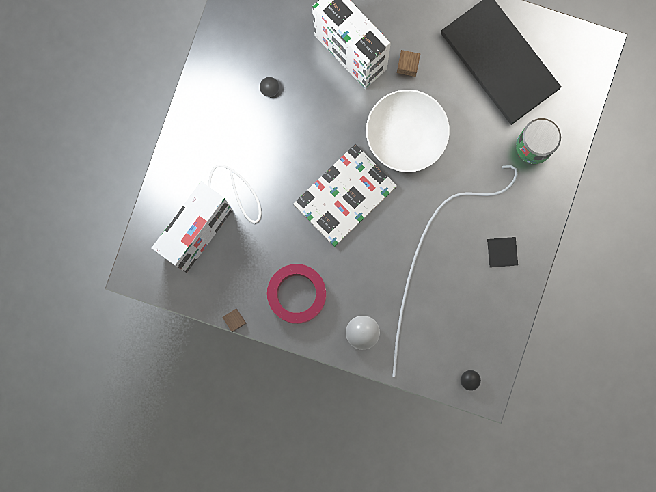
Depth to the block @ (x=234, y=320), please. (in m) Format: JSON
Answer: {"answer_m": 2.66}
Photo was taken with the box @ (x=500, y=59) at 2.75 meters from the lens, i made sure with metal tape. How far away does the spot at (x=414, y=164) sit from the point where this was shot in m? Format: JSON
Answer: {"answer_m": 2.74}
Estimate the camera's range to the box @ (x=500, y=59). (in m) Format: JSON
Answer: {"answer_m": 2.75}
